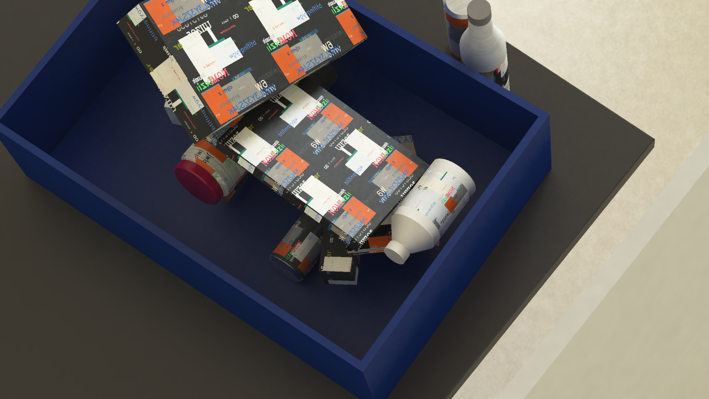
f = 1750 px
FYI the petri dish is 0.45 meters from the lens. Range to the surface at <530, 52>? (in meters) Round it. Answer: 3.2
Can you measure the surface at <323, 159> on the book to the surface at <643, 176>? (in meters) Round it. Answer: 1.1
